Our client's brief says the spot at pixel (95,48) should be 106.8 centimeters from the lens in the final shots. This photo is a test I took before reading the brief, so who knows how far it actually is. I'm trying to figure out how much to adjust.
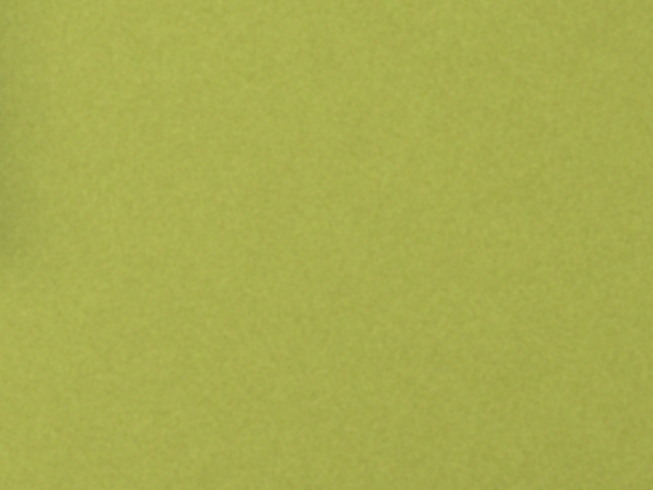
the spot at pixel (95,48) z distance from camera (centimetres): 18.4
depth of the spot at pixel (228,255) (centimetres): 17.9
